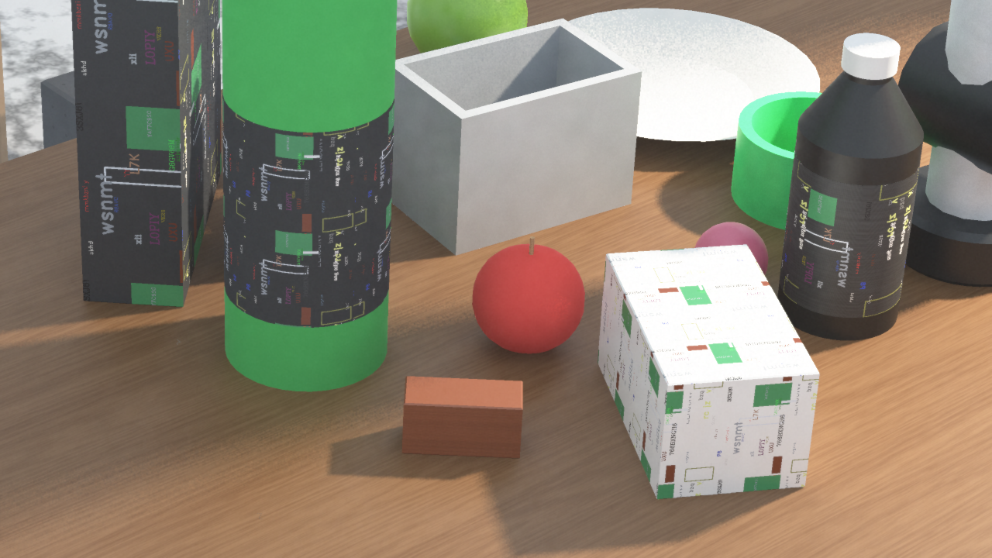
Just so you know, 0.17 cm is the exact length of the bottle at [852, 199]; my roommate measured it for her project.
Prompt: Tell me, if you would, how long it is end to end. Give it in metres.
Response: Roughly 0.17m. The 0.17 cm figure must have the wrong number or unit.

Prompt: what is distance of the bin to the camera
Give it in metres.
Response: 1.5m.

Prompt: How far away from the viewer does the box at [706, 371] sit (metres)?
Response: 1.3m.

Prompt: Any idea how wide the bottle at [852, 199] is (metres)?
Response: 0.07m.

